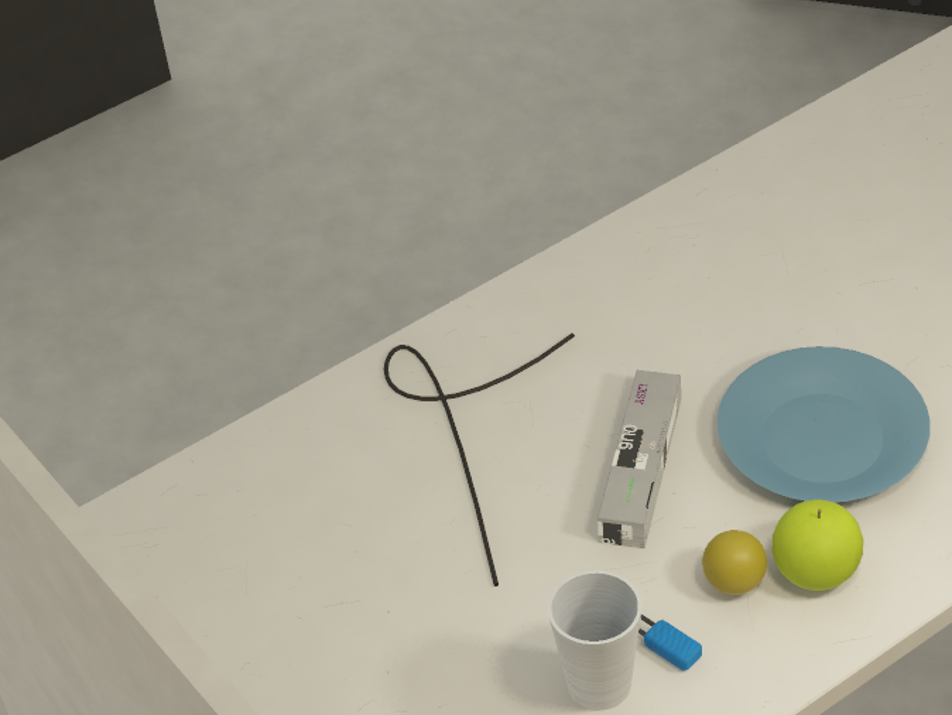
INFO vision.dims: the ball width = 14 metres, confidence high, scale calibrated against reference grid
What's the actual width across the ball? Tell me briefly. It looks closer to 0.05 metres, so I'd double-check that 14 metres.
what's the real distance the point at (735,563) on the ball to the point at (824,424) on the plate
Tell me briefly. About 0.23 metres.
